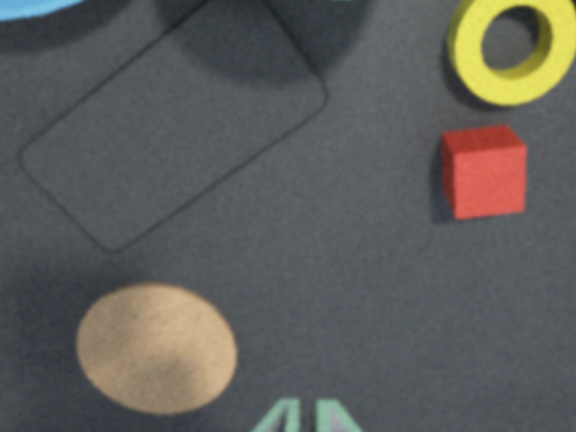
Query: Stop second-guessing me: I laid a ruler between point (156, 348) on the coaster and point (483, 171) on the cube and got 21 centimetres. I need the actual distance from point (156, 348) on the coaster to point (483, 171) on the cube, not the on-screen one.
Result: 21 centimetres
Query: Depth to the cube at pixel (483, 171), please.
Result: 30.9 centimetres
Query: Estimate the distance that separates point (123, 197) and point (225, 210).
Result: 5.2 centimetres
